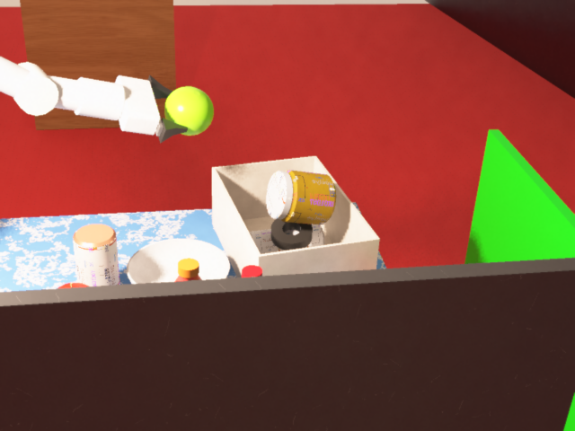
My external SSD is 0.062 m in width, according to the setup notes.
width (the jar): 0.08 m.
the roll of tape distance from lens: 1.39 m.
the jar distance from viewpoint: 1.34 m.
